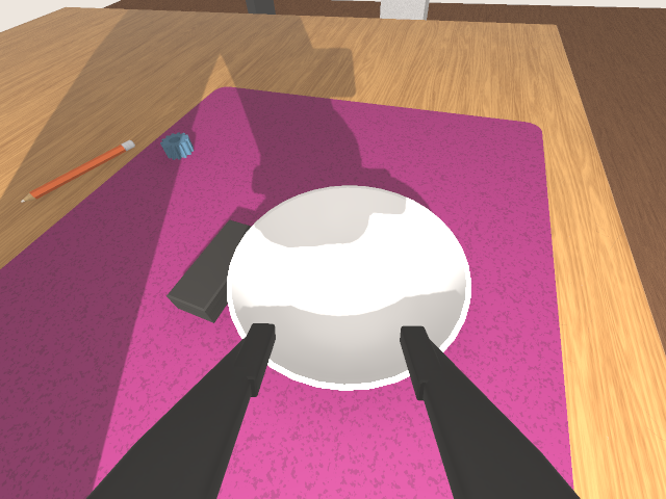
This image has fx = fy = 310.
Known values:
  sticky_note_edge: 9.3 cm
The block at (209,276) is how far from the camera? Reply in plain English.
22.6 cm.

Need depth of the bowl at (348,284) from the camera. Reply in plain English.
Somewhere near 23.5 cm.

